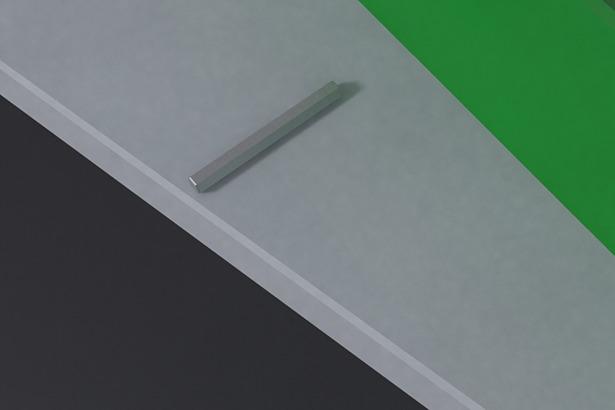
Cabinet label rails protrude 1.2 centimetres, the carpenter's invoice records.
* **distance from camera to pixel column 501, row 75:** 26 centimetres
